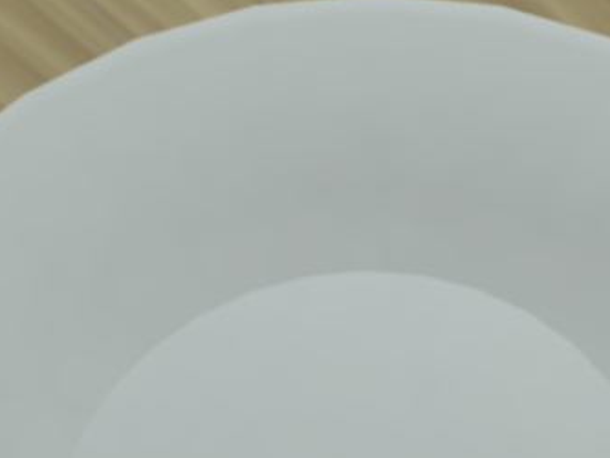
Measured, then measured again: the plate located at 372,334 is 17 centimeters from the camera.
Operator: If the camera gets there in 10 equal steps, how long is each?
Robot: 1.7 centimeters
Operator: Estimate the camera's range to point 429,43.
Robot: ~14.5 centimeters
